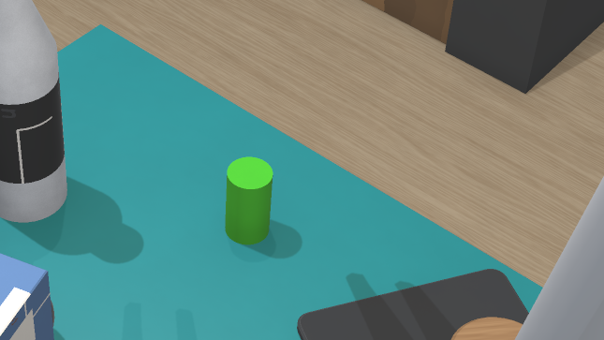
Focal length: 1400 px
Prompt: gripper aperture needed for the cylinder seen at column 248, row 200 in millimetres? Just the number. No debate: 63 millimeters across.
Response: 63

